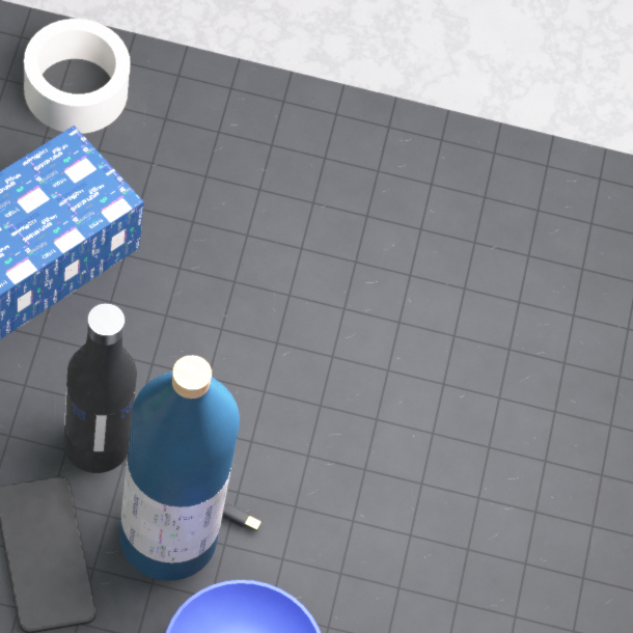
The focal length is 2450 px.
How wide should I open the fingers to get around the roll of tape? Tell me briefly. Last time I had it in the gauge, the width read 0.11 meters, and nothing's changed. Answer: 0.11 meters
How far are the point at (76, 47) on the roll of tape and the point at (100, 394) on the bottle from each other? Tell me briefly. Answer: Straight line: 0.52 meters.
